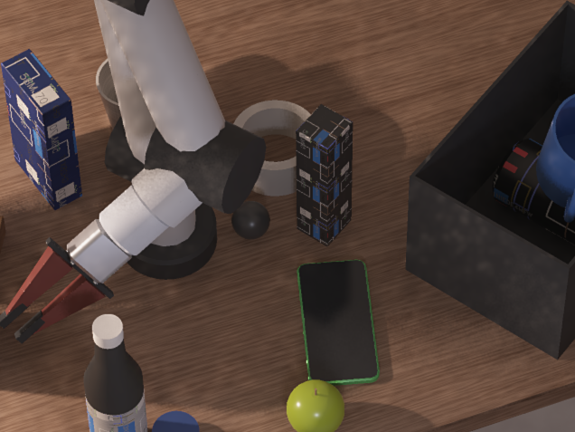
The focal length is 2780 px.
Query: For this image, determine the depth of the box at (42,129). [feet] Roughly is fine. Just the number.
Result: 10
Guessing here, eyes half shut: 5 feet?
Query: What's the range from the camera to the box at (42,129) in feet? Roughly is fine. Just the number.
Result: 10
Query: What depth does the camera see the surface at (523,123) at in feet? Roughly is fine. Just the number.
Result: 10
